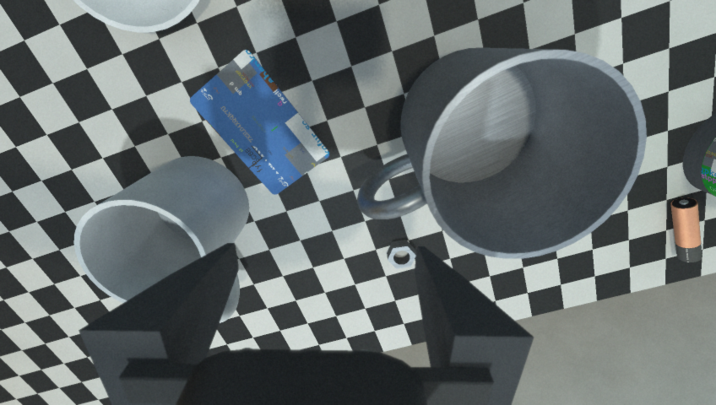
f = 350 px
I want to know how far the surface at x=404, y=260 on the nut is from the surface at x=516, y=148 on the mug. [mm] 116
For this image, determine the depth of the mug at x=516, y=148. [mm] 239
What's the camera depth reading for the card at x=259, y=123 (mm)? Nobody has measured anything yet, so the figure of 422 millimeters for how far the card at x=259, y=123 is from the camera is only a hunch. 238
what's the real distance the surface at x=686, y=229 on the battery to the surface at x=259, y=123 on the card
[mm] 314
